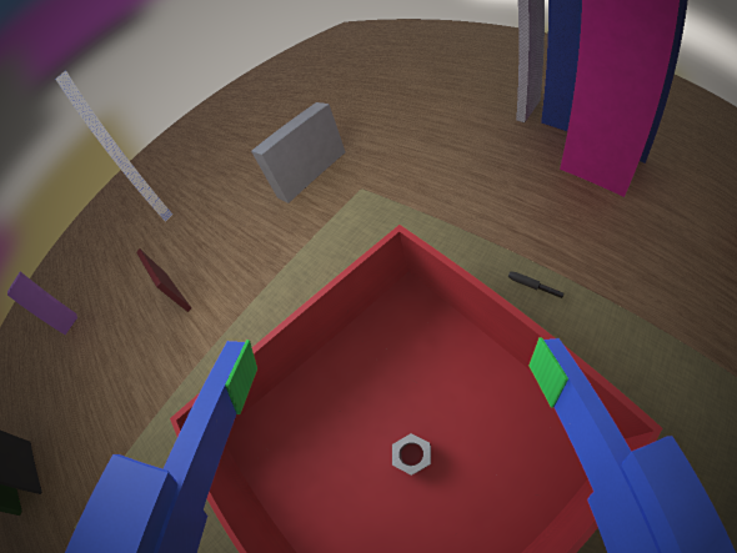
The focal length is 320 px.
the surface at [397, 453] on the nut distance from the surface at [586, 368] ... 0.167 meters
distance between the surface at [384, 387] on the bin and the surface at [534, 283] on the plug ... 0.189 meters
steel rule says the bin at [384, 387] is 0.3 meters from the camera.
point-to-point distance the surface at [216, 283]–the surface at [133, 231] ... 1.339 meters
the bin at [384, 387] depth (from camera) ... 0.3 meters
